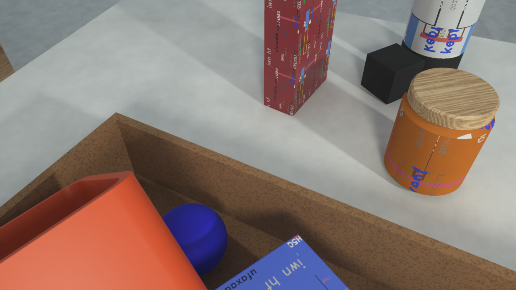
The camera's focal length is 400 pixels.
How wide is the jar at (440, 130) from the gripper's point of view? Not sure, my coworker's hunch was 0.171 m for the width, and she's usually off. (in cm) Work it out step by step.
Depth: about 35.1 cm
Opposite edges: (398, 108), (478, 152)
Span in the image = sqrt((478 - 398)^2 + (152 - 108)^2) = 91 px
Actual span = depth * span in the image / focal length = 35.1 * 91 / 400 = 8.0 cm
